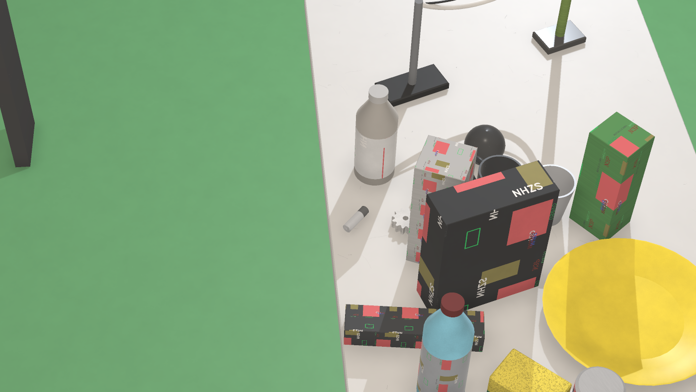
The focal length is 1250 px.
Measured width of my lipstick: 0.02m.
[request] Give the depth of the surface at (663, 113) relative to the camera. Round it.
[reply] Close to 2.1m.
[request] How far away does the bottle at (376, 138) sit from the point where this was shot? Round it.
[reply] Roughly 1.9m.
